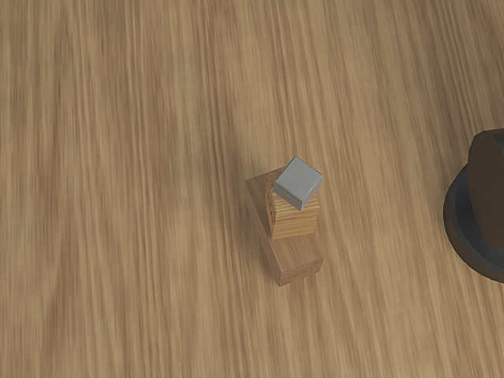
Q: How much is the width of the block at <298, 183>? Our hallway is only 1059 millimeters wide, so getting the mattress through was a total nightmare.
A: Roughly 30 millimeters.
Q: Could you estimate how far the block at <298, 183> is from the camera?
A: Roughly 584 millimeters.
